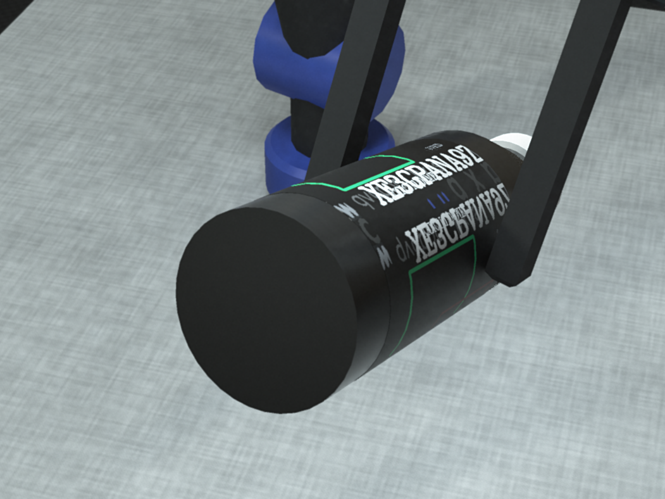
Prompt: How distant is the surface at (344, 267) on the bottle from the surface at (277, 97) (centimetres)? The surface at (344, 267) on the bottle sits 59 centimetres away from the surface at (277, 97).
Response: 59

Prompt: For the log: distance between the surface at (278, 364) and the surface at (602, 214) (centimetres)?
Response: 50.2

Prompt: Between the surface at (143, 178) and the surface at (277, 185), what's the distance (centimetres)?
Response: 8.5

